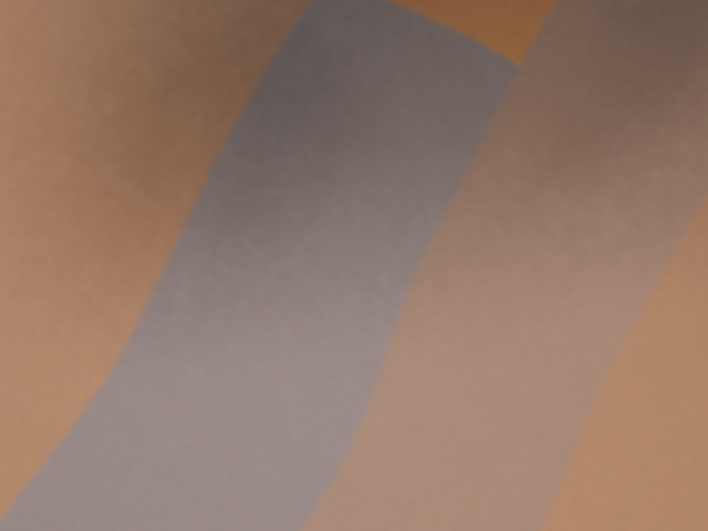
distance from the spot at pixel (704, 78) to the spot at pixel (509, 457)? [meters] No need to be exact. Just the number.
0.09
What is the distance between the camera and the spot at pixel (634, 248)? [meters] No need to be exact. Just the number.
0.2
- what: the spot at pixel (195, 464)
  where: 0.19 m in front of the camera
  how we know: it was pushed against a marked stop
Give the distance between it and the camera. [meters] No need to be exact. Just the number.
0.19
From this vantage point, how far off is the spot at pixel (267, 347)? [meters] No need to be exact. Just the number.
0.19
